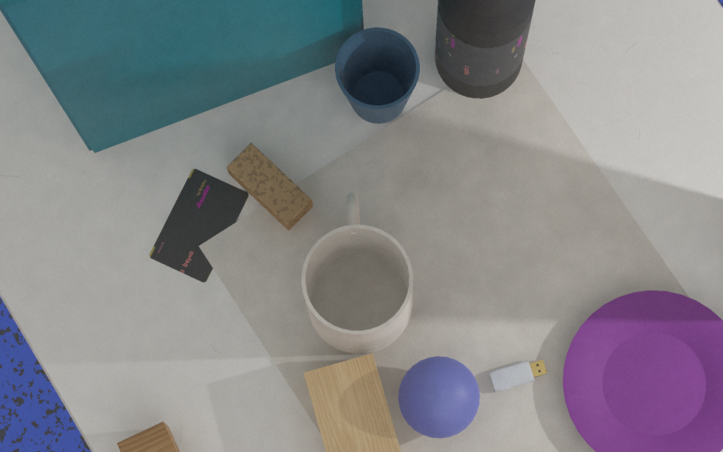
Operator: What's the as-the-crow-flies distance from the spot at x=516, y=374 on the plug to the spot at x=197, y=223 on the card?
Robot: 1 foot
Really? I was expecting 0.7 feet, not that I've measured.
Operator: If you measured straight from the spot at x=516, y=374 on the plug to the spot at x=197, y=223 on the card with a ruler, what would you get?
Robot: 1 foot
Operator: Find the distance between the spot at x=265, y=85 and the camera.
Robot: 5.6 feet
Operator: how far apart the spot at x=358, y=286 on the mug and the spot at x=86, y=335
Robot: 0.8 feet
